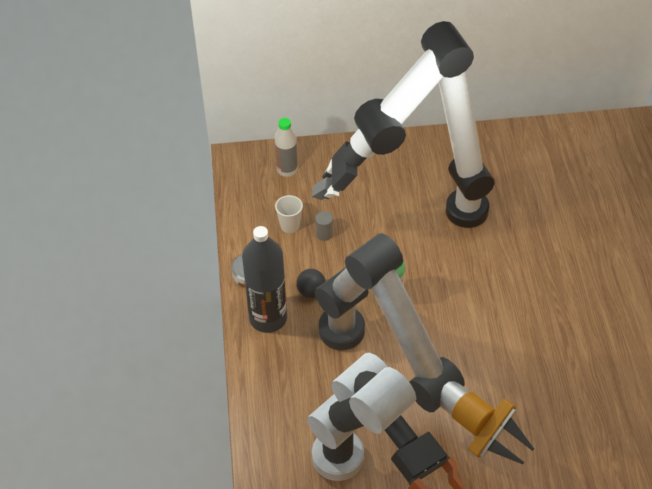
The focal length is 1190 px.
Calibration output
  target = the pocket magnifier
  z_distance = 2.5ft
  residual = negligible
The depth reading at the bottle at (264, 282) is 8.4ft.
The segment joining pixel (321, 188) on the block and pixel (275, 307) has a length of 0.9ft.
